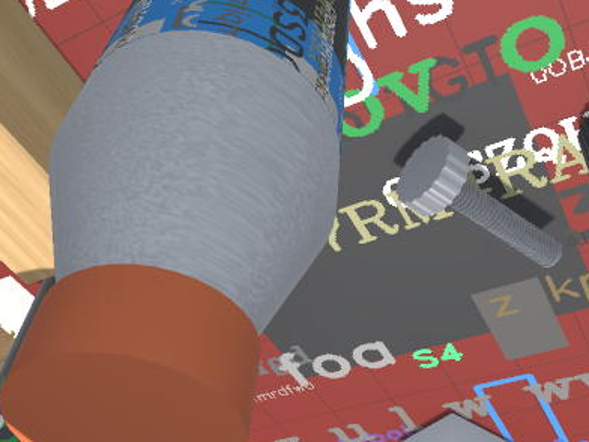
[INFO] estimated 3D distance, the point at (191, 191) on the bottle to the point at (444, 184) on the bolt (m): 0.12
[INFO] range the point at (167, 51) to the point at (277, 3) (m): 0.03
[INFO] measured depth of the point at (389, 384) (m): 0.31
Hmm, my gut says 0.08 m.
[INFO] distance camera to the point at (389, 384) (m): 0.31
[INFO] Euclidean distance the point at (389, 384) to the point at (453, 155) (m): 0.14
